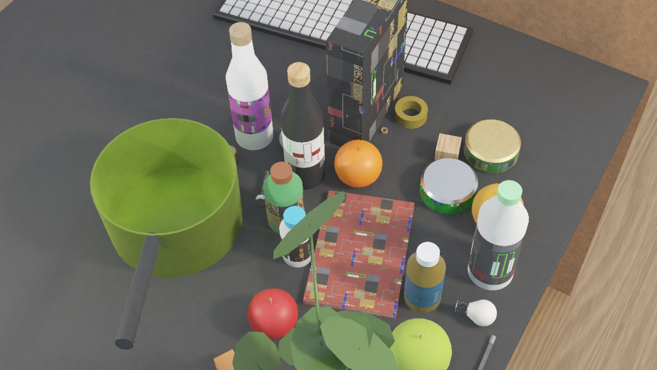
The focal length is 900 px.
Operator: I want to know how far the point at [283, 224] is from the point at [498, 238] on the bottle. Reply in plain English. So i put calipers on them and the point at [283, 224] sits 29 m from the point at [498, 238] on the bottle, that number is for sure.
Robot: 29 m can't be right. It looks like about 29 cm.
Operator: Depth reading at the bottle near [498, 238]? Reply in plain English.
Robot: The bottle near [498, 238] sits about 115.4 cm away.
